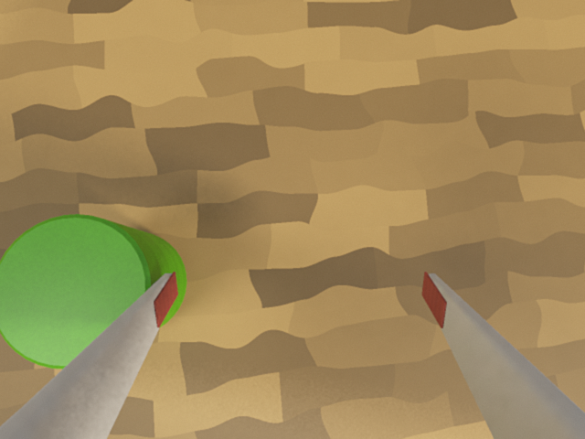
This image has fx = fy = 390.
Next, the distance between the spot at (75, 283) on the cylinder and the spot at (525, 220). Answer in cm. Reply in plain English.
Going straight from the spot at (75, 283) on the cylinder to the spot at (525, 220) covers 16.6 cm.
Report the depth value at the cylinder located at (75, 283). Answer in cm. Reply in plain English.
Measured from the camera, the cylinder located at (75, 283) is 9.7 cm away.
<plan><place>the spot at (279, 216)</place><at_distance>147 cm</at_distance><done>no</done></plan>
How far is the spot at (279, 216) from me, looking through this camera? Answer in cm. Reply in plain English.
The camera depth at the spot at (279, 216) is 15.4 cm.
